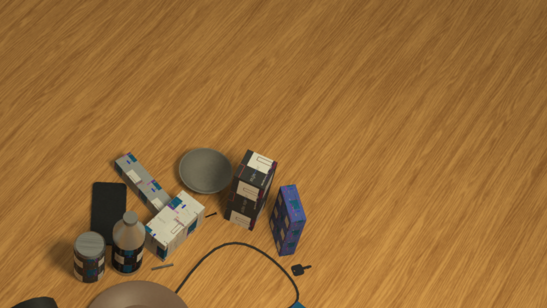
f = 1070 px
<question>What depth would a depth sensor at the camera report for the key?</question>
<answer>That's 2.41 m.</answer>
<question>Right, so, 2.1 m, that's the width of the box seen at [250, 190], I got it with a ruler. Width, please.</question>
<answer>It looks closer to 0.08 m, so I'd double-check that 2.1 m.</answer>
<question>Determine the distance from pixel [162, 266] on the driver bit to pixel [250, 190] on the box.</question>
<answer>roughly 0.26 m</answer>
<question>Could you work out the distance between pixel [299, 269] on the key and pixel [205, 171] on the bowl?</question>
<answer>It comes to 0.32 m.</answer>
